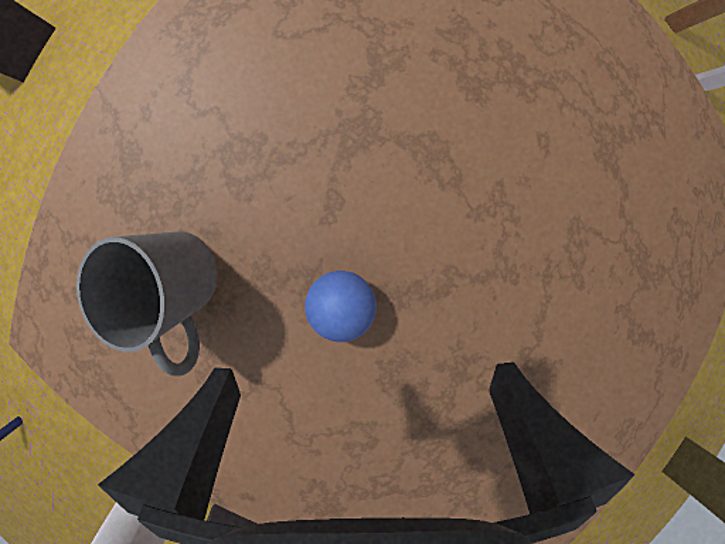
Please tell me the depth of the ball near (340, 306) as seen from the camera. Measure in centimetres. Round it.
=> about 24 centimetres
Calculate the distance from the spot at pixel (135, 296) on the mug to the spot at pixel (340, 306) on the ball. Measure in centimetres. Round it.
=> about 18 centimetres
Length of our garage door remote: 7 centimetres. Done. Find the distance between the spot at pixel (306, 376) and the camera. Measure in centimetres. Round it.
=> about 30 centimetres
